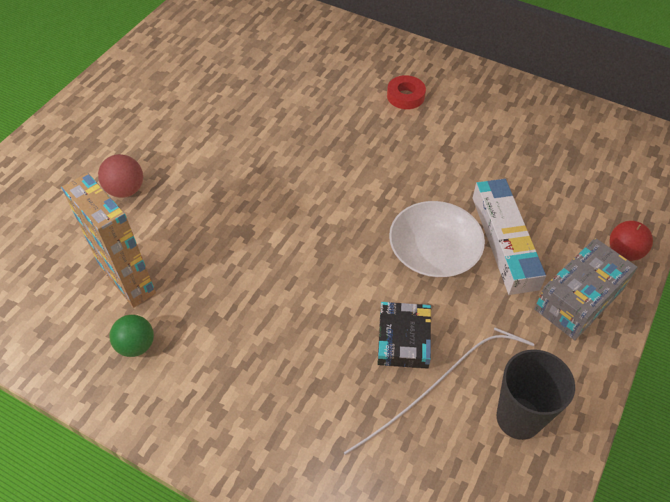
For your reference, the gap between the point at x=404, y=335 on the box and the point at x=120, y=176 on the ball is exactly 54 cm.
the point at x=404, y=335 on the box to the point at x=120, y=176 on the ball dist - 54 cm
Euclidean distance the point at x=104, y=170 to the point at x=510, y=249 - 67.8 cm
